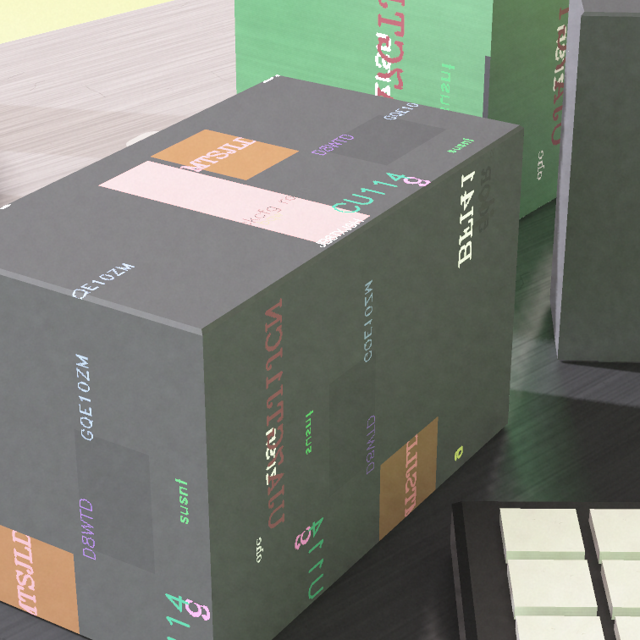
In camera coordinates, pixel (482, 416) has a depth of 16.4 inches.
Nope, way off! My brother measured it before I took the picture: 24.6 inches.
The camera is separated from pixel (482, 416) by 24.6 inches.
